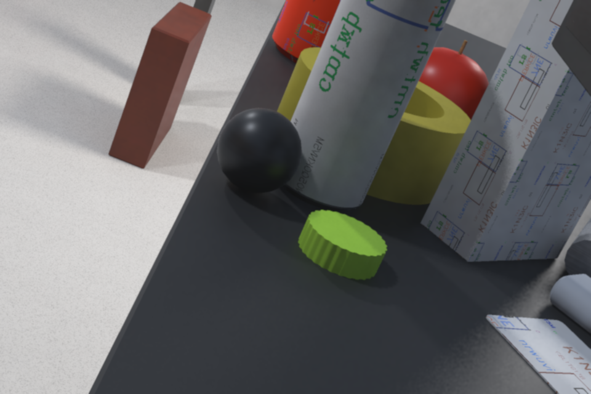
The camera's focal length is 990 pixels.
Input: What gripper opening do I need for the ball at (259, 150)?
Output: 4 cm
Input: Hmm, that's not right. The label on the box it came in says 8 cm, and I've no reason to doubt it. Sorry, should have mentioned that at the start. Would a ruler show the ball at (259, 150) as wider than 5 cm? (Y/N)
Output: Y
